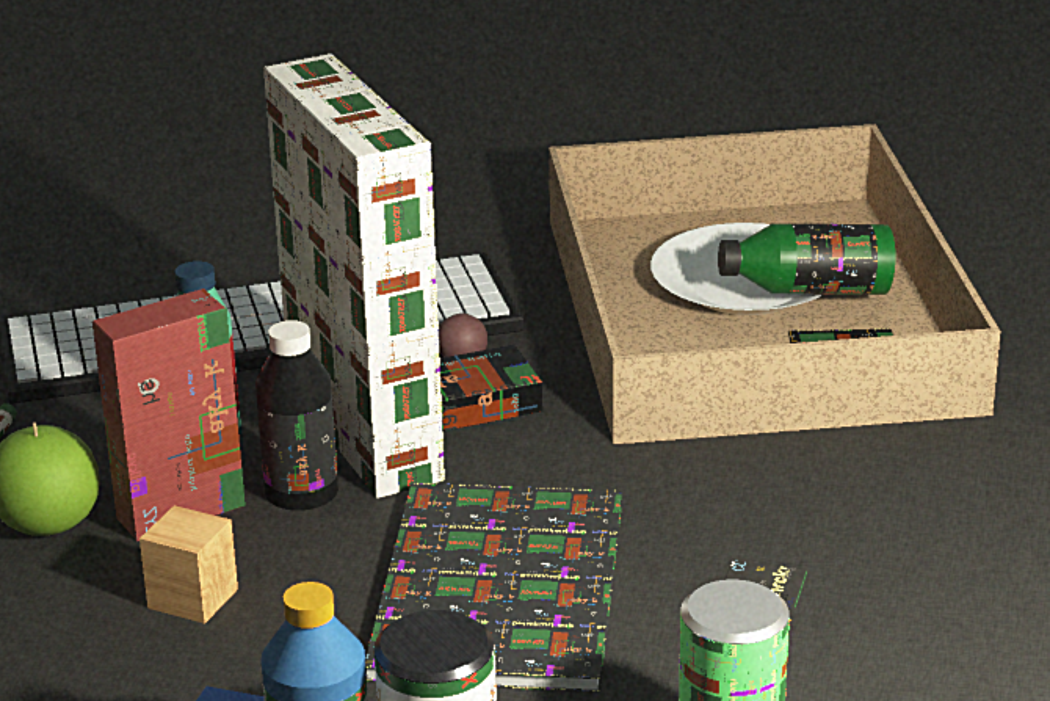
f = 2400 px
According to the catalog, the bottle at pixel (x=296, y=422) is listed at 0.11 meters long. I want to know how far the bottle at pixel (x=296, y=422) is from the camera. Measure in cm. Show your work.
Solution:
True size = 11.0 cm (given)
Opposite edges: (288, 322), (303, 508)
Size in the image = √((303 − 288)² + (508 − 322)²) = 187 px
Distance = focal length × true size / size in the image = 2400 × 11.0 / 187 = 141.2 cm
